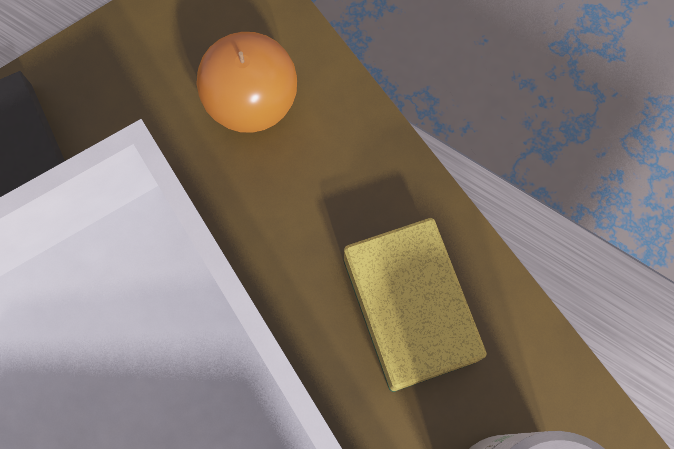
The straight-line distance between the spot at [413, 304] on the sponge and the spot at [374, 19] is 90.6 centimeters.
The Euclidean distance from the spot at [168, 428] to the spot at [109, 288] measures 9.2 centimeters.
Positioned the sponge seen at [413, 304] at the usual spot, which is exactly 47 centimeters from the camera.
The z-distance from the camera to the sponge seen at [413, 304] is 47 centimeters.
